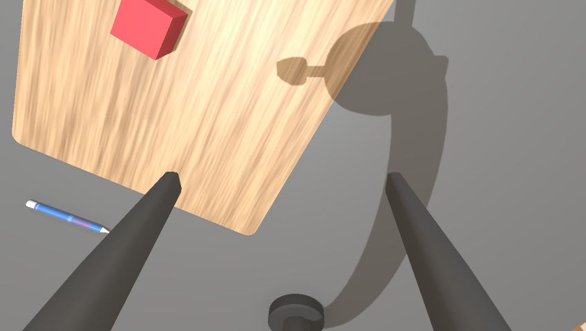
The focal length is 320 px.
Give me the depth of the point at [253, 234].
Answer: ~17.9 in
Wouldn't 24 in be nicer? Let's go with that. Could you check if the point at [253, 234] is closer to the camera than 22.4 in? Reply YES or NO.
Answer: YES
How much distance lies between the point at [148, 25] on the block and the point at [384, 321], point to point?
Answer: ~21 in
